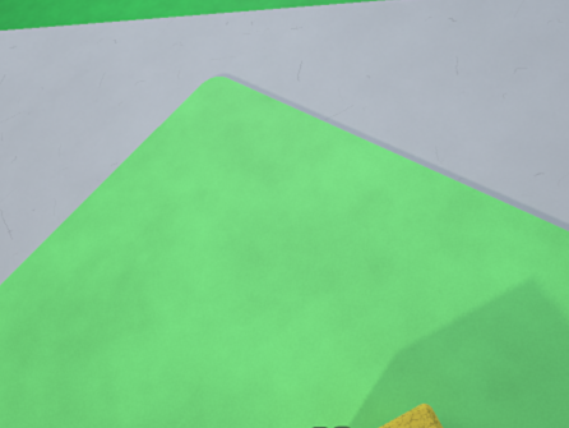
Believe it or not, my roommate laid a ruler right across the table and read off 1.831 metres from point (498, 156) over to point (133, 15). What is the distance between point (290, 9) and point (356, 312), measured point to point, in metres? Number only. 0.241
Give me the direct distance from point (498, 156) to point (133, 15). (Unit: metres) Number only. 1.831
